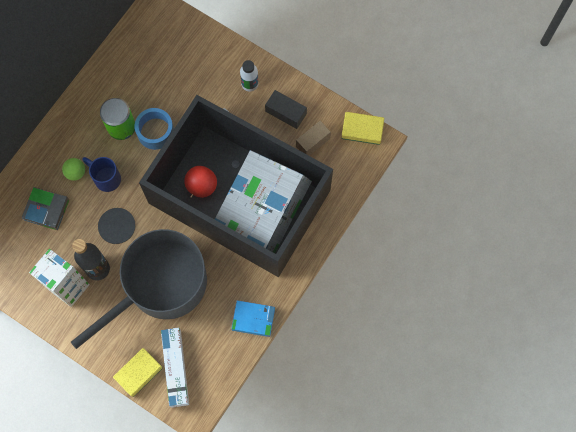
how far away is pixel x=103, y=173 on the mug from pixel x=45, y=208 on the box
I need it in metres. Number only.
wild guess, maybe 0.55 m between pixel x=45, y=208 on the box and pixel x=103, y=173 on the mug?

0.17

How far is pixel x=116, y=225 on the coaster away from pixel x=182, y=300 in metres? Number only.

0.26

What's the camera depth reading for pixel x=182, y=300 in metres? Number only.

2.43

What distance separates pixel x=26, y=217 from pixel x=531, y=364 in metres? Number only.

1.56

